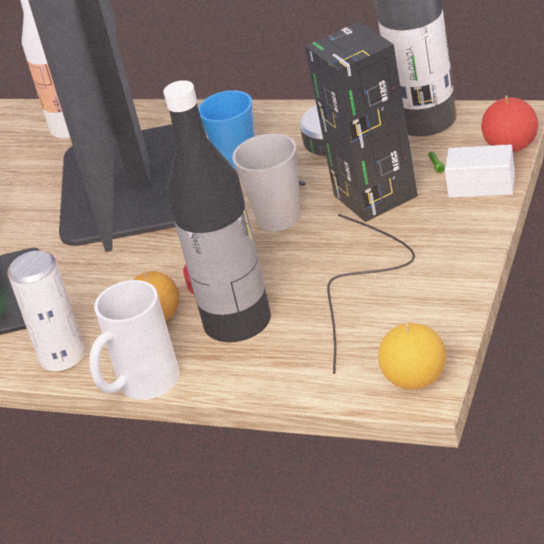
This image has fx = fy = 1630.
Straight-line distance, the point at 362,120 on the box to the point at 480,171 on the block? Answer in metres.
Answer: 0.15 meters
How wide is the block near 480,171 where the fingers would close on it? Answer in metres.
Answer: 0.08 meters
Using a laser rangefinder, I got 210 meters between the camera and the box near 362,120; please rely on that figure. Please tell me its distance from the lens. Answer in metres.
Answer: That 210 meters doesn't fit this picture. I'd estimate 1.8 meters.
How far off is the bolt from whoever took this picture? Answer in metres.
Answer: 1.92 meters
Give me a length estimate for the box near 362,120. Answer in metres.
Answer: 0.22 meters
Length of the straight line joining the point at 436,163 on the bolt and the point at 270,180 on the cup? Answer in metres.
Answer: 0.21 meters
